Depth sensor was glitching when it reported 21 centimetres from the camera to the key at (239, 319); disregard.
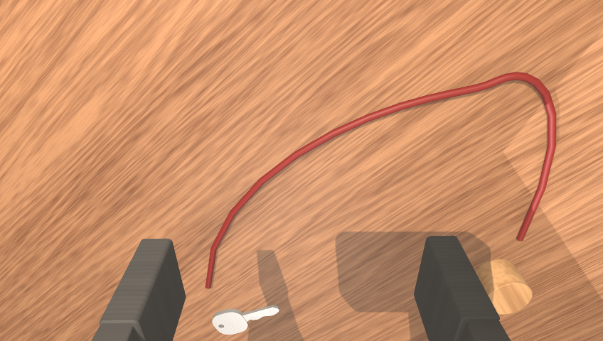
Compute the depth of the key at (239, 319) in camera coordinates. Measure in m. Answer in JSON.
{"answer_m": 0.27}
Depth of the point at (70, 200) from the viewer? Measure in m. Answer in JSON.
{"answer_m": 0.217}
